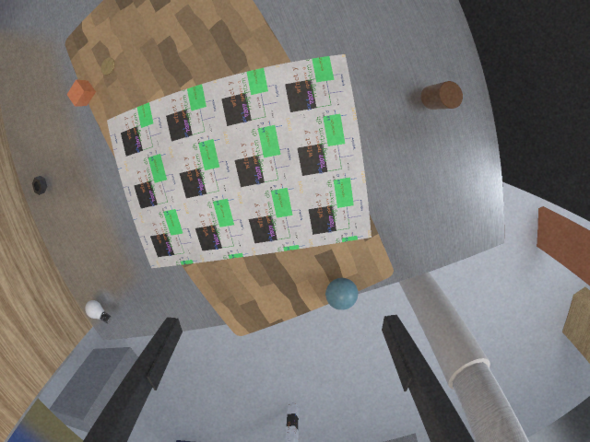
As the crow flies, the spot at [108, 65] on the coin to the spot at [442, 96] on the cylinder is 38.3 cm.
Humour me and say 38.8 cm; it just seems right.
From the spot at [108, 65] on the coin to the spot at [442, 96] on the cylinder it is 38.3 cm.
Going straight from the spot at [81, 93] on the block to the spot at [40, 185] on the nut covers 17.9 cm.
